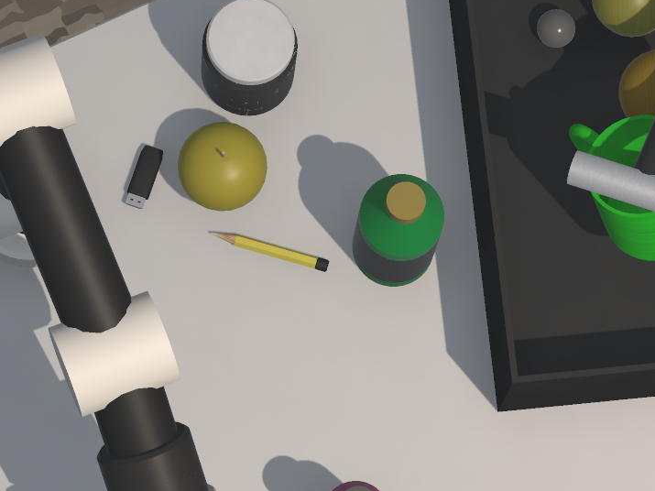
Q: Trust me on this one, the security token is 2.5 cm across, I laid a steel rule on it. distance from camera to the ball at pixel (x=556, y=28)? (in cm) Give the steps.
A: Actual span: about 3.0 cm
Endpoints: (537, 28), (574, 28)
Span in pixels = 574 - 537 = 37 px
Focal length: about 3590 px
Depth = focal length * actual span / span in pixels = 3590 * 3.0 / 37 = 291.1 cm
